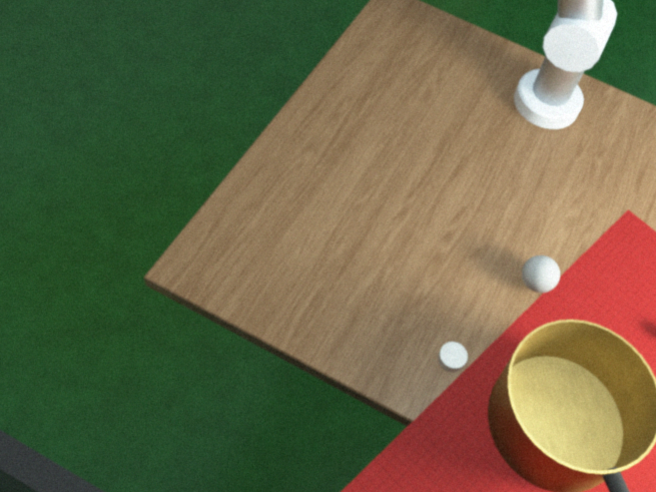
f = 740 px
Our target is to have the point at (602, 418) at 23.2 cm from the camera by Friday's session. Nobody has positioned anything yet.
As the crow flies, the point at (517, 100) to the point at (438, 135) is 16.8 cm.
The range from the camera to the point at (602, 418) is 101.6 cm.
